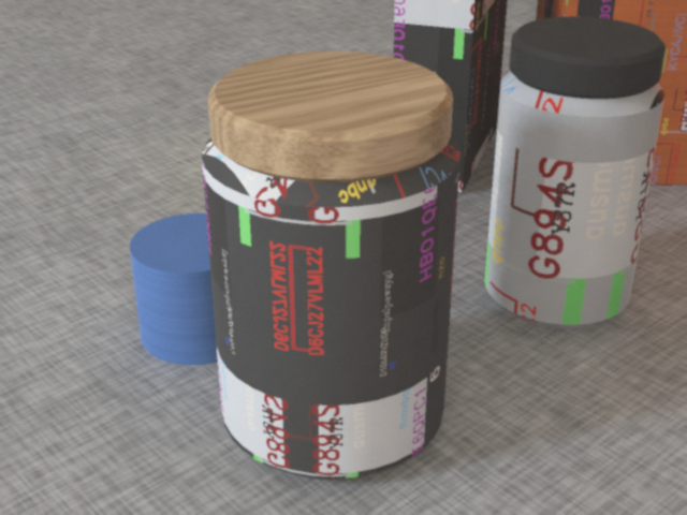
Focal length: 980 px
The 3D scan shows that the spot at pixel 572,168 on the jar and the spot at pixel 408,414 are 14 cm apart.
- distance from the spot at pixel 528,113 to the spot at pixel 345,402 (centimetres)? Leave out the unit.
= 16.2
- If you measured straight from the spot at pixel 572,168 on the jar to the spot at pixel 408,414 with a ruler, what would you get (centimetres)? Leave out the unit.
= 14
